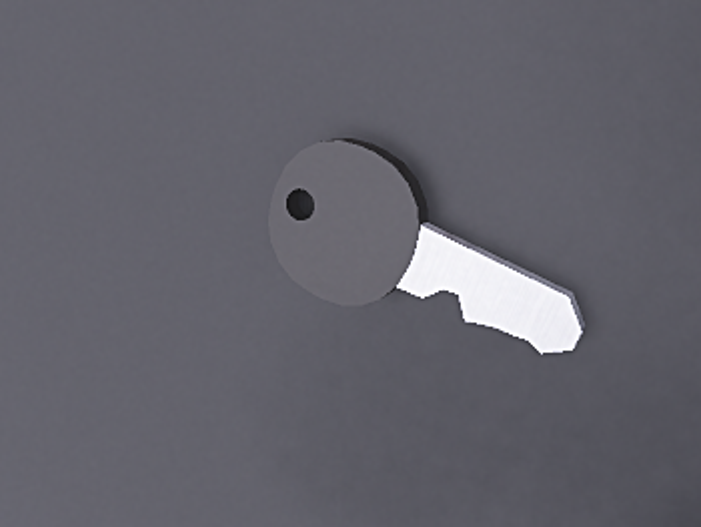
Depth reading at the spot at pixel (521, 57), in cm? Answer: 10.6 cm.
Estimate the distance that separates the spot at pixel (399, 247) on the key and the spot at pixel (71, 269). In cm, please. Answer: Approximately 5.5 cm.
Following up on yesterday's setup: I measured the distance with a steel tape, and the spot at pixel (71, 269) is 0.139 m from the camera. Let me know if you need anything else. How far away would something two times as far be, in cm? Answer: It works out to 27.8 cm.
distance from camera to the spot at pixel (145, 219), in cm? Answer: Depth: 13.1 cm.
